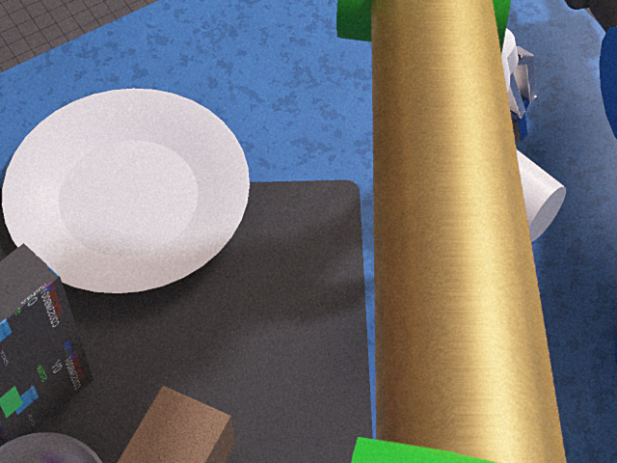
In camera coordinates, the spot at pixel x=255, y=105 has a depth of 121.9 cm.
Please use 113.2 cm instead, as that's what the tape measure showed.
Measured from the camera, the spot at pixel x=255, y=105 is 113.2 cm away.
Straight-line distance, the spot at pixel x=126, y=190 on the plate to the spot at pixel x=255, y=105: 13.6 cm.
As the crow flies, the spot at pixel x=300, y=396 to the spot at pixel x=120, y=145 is 27.3 cm.
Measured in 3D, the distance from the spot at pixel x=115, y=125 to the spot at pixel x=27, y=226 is 11.9 cm.
